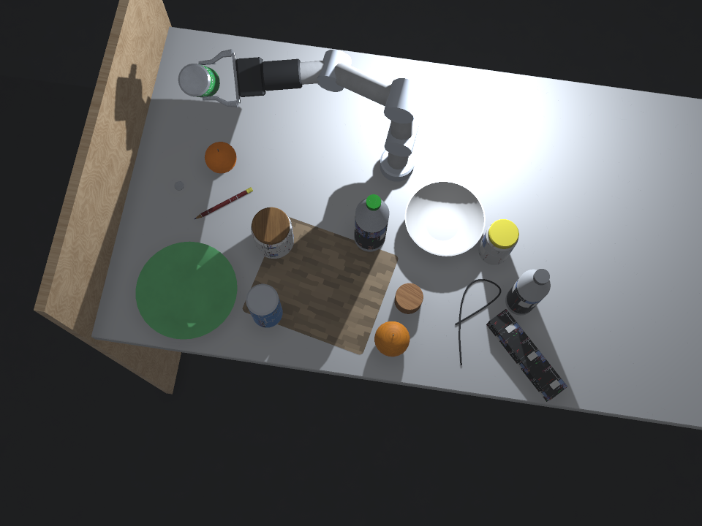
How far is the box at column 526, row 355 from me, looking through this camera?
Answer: Roughly 162 centimeters.
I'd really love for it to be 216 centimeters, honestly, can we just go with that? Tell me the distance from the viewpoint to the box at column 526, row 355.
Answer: Roughly 162 centimeters.
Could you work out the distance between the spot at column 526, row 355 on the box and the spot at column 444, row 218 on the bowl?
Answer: Roughly 36 centimeters.
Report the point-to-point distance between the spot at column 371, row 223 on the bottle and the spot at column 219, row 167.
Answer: Roughly 39 centimeters.
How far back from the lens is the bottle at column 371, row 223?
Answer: Roughly 157 centimeters.
